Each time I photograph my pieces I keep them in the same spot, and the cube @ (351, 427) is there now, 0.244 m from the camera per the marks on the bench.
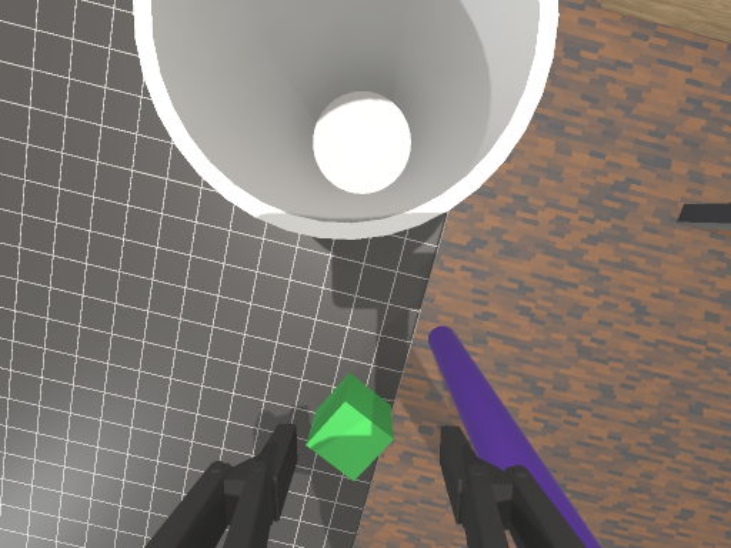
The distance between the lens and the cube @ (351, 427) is 0.244 m.
